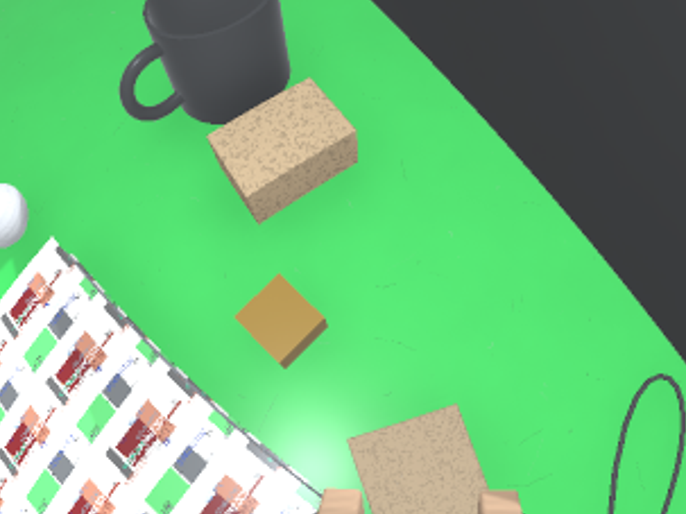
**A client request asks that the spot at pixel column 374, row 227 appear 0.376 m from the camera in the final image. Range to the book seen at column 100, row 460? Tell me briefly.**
Roughly 0.235 m.

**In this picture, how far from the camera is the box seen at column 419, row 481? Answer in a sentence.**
The depth is 0.227 m.

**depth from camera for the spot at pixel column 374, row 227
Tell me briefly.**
About 0.304 m.

